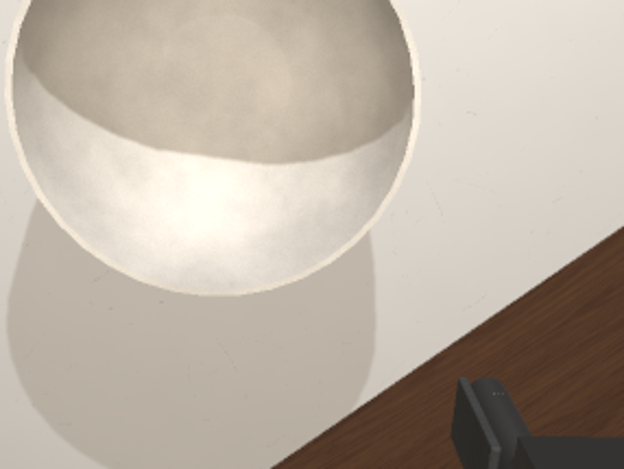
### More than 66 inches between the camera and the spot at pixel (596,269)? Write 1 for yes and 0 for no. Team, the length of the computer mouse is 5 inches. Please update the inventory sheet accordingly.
0

